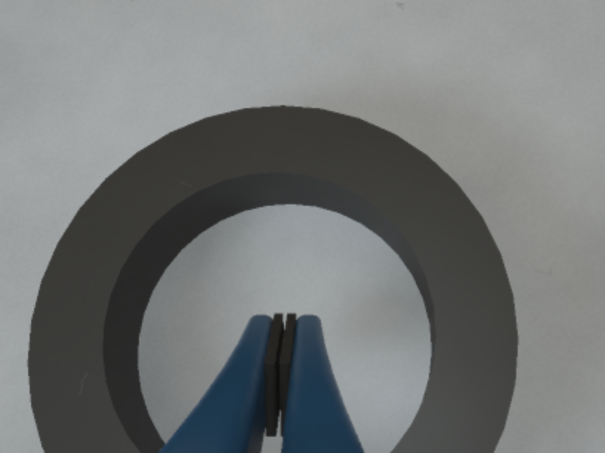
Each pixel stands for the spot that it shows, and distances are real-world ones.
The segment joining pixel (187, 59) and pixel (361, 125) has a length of 6.7 cm.
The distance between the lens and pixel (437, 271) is 16.5 cm.
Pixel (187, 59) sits 21.7 cm from the camera.
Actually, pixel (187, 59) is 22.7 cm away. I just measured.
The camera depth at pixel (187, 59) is 22.7 cm.
